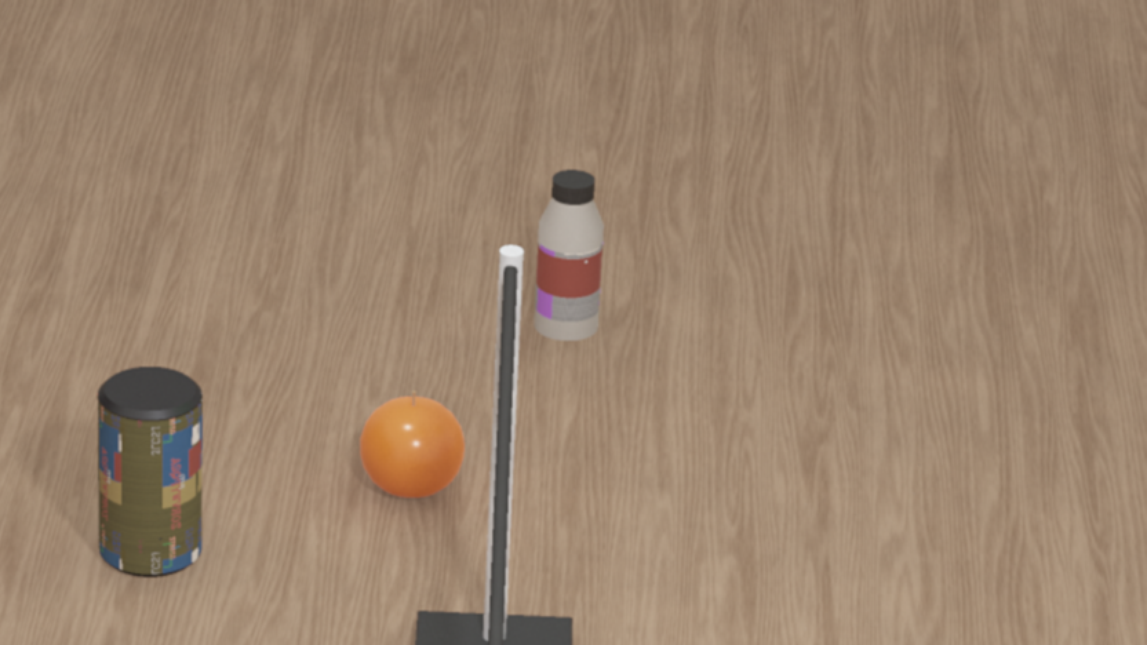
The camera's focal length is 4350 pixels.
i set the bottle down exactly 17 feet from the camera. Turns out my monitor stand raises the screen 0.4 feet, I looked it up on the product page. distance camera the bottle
You said it's 17 feet.
